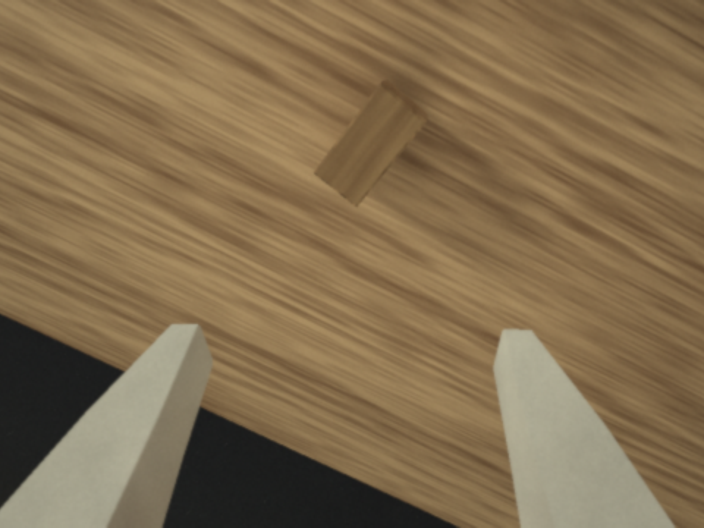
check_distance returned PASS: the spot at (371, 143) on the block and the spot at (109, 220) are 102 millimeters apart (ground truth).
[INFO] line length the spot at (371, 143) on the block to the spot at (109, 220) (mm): 102
